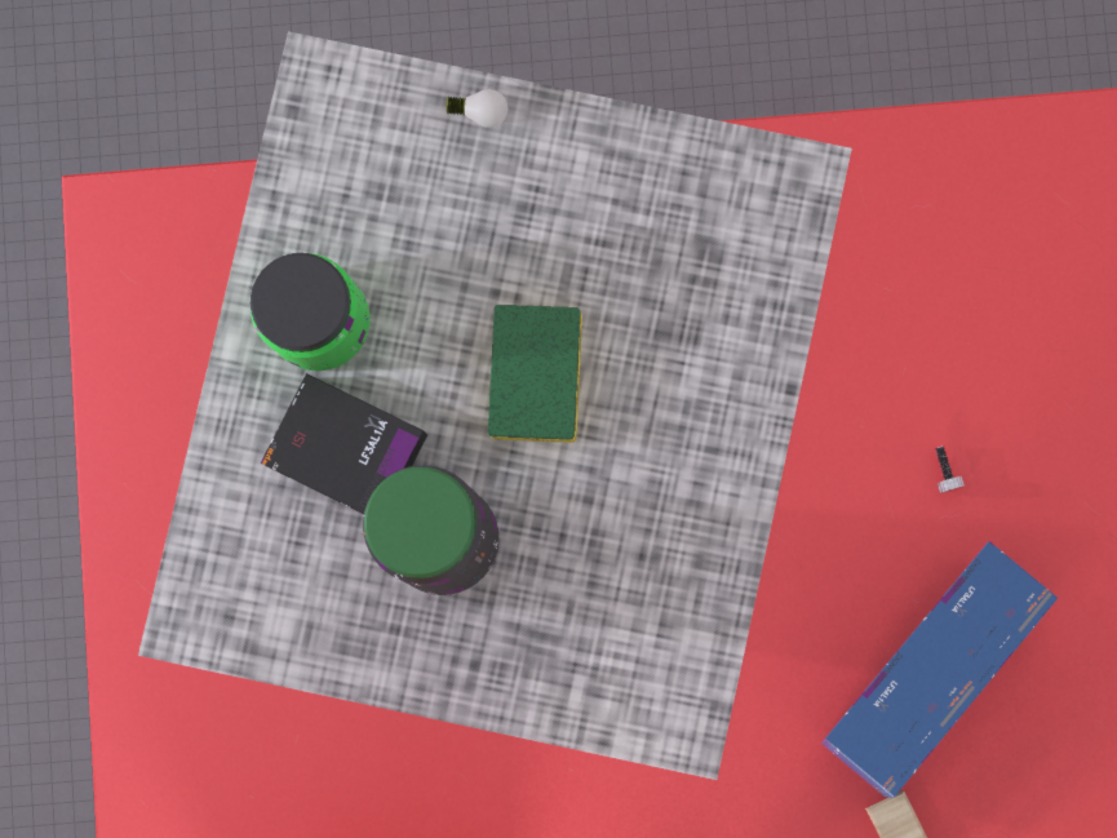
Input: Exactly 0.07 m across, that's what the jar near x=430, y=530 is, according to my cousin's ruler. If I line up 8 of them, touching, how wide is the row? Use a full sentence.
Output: Going by the figure you gave, it's 0.56 m.
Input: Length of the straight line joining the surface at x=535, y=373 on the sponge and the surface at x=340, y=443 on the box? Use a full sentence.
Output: The surface at x=535, y=373 on the sponge and the surface at x=340, y=443 on the box are 0.13 m apart.
